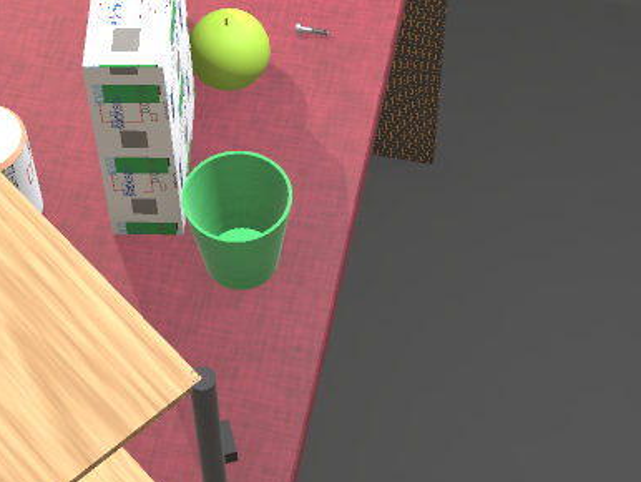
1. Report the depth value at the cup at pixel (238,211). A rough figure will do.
around 144 centimeters
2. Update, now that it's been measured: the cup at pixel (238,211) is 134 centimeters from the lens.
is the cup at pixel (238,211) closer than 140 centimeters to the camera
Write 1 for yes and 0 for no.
1
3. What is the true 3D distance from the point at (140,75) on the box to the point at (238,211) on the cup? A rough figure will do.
around 19 centimeters
